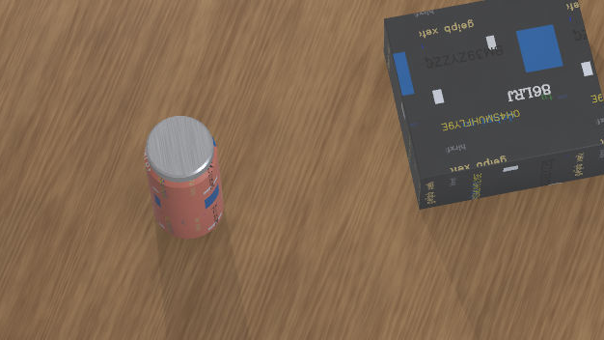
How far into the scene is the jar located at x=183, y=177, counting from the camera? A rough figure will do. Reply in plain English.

I'd say 285 cm.

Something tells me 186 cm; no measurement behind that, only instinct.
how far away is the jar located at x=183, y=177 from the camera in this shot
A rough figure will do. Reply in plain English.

Close to 285 cm.

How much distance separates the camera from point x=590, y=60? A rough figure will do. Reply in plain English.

Roughly 297 cm.

